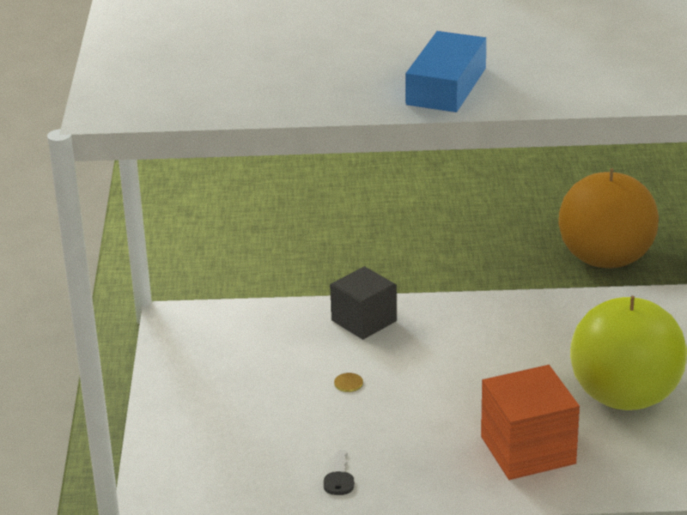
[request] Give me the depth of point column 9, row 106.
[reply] The camera is 3114 millimetres from point column 9, row 106.
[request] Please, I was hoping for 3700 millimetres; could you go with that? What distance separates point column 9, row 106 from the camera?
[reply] Point column 9, row 106 sits about 3114 millimetres away.
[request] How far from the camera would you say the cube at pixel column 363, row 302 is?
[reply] About 1210 millimetres.
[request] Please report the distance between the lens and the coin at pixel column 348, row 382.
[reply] The camera is 1183 millimetres from the coin at pixel column 348, row 382.
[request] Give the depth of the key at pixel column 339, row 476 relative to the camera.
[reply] The camera is 1098 millimetres from the key at pixel column 339, row 476.
